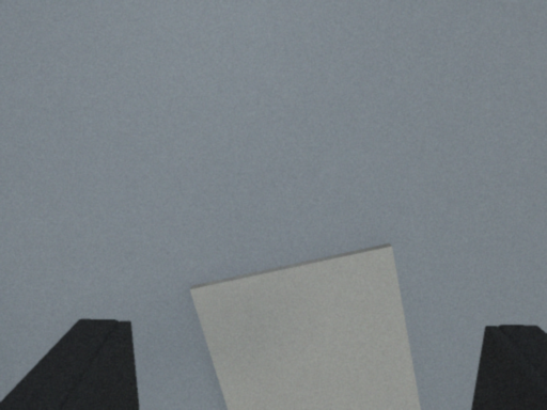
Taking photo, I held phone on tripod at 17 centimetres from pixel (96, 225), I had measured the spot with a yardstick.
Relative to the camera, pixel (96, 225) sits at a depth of 17 centimetres.
